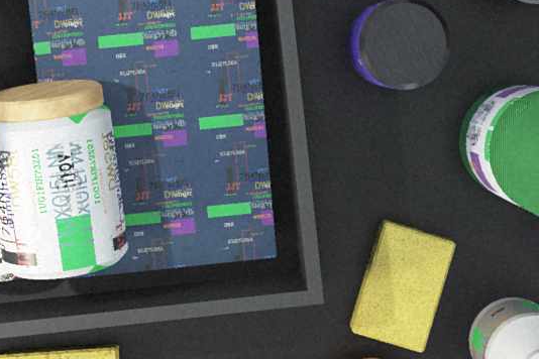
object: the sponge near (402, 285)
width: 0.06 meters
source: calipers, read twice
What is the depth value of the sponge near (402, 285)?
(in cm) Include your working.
Actual span ≈ 6.0 cm (your figure)
Edges: (365, 274), (439, 296)
Span in the image = √((439 − 365)² + (296 − 274)²) = 77 px
Focal length ≈ 1830 px
Depth = focal length × actual span / span in the image = 1830 × 6.0 / 77 = 142.6 cm
